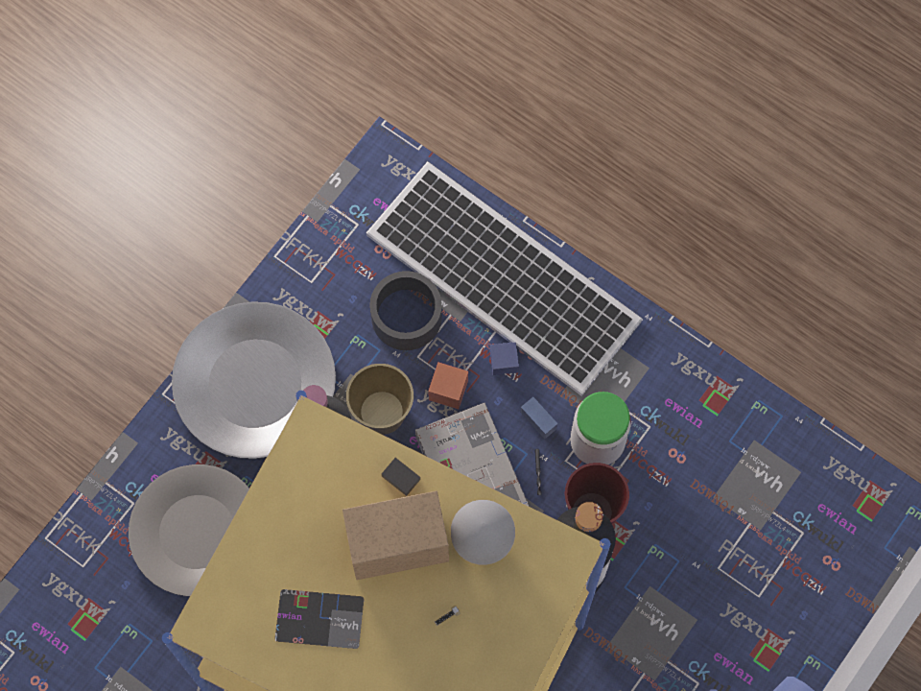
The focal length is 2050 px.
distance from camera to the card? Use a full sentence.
The distance from the camera to the card is 2.08 metres.
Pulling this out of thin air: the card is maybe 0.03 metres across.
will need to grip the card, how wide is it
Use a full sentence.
Width-wise, the card comes in at 0.05 metres.
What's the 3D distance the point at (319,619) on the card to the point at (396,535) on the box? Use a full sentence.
In the real scene, the point at (319,619) on the card and the point at (396,535) on the box are separated by 0.13 metres, point to point.
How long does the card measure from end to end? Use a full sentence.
The overall length of the card works out to 0.09 metres.
